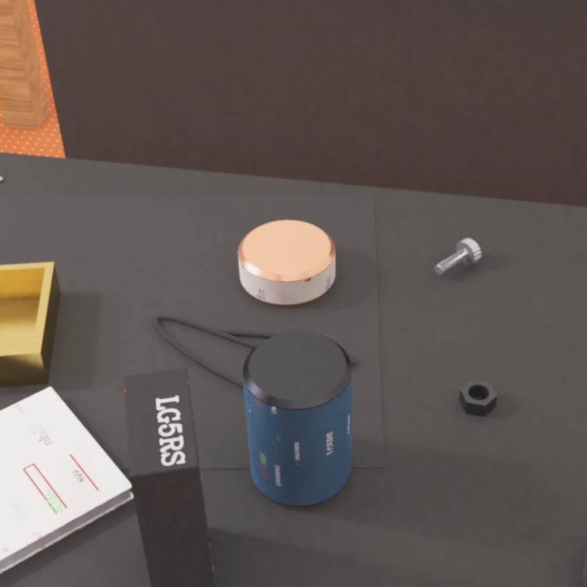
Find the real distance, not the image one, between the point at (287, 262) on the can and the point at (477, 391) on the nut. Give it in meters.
My estimate is 0.203 metres.
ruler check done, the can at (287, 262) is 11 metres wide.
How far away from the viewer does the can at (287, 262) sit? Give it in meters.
About 0.932 metres.
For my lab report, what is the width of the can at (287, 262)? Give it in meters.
Roughly 0.082 metres. The 11 metres figure must have the wrong number or unit.
